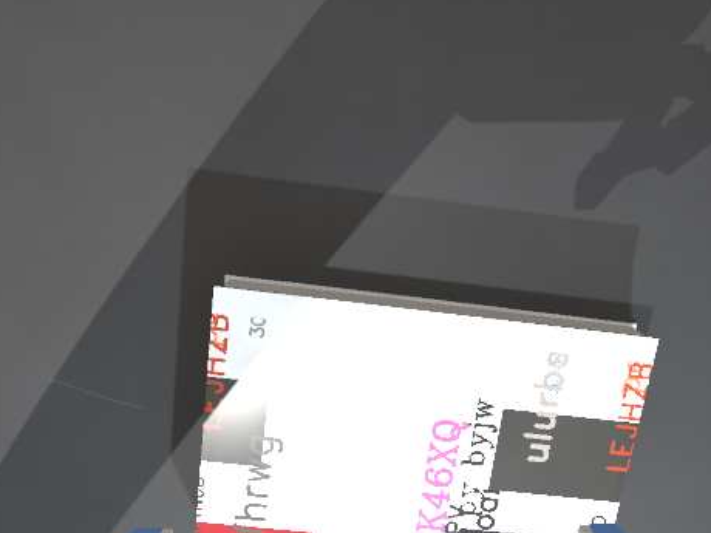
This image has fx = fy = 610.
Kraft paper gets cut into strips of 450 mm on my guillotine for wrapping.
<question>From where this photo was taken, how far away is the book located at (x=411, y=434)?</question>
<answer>About 245 mm</answer>
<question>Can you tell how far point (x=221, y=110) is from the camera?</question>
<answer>About 240 mm</answer>
